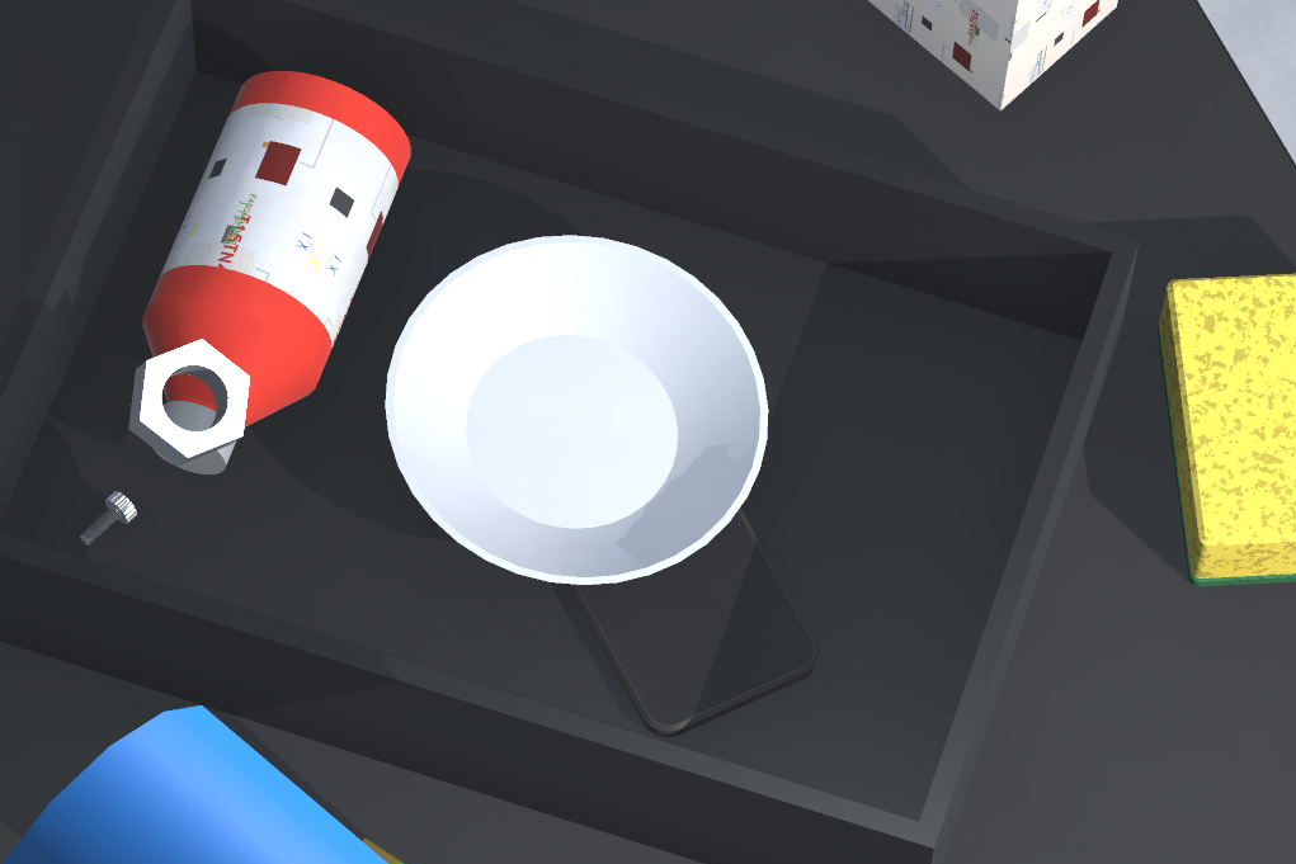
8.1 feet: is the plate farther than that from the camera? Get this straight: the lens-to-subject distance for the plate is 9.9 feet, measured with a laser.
Yes.
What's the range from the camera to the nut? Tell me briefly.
The camera is 9.6 feet from the nut.
